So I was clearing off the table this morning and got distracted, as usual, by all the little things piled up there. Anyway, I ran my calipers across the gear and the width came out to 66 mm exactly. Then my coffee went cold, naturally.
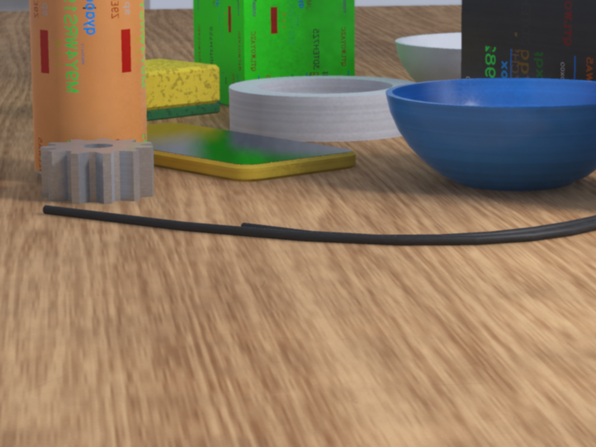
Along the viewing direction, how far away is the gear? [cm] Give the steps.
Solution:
Physical size ≈ 6.6 cm (your figure)
Edges: (41, 171), (153, 171)
Apparent size = 153 - 41 = 112 px
Focal length ≈ 1990 px
Depth = focal length · physical size / apparent size = 1990 · 6.6 / 112 = 117.3 cm
